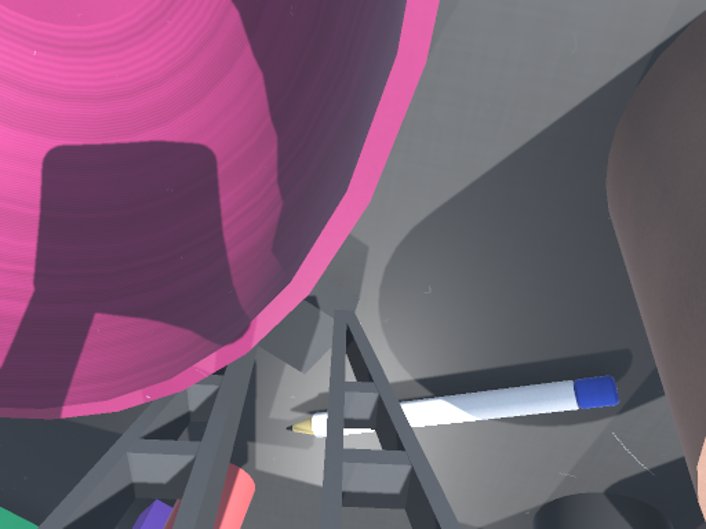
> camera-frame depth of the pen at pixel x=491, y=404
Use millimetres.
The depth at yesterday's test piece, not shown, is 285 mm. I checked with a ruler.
183 mm
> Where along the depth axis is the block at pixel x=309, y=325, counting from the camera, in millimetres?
169 mm
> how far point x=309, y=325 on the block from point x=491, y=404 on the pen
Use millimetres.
66 mm
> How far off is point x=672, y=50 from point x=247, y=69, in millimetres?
90 mm
